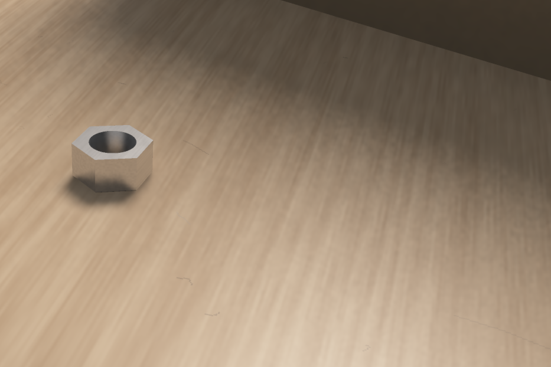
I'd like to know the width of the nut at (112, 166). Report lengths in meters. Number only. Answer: 0.022
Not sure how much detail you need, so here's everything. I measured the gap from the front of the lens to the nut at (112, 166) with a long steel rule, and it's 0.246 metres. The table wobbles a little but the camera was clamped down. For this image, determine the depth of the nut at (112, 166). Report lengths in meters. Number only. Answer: 0.246
